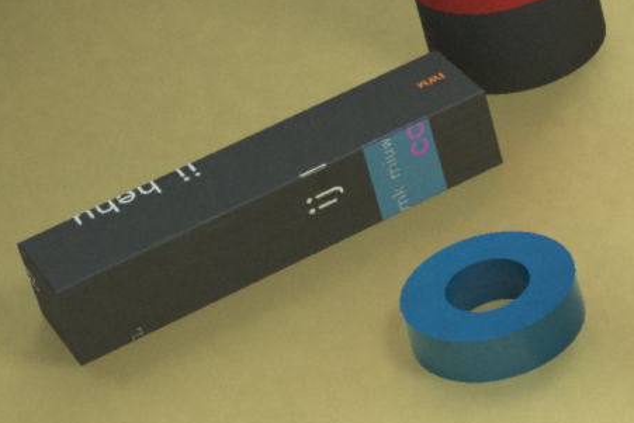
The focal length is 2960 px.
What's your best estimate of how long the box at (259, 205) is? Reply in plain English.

Somewhere around 0.19 m.

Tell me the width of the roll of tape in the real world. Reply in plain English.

I'd say 0.065 m.

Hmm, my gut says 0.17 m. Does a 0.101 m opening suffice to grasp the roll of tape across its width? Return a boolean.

true

